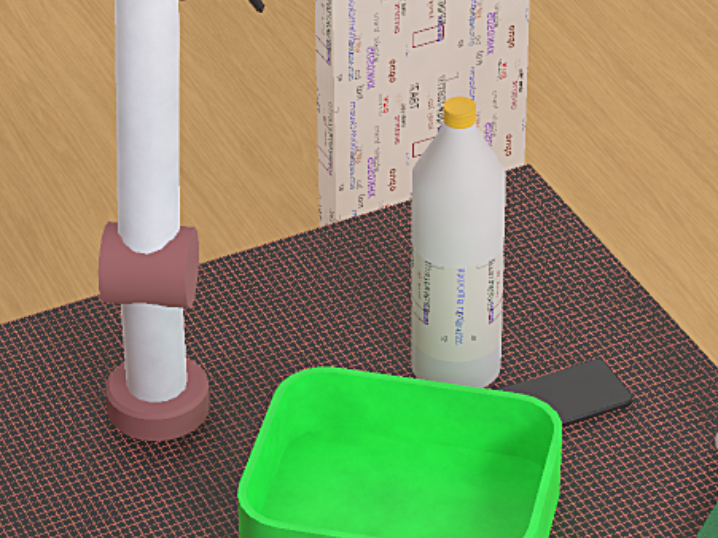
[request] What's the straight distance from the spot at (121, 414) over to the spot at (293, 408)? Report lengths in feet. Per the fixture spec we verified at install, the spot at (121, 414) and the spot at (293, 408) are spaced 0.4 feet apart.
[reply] 0.4
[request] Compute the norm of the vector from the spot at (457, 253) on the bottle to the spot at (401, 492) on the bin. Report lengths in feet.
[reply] 0.6
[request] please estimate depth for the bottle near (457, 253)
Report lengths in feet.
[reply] 6.6
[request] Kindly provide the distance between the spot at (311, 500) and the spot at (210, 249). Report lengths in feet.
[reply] 4.1
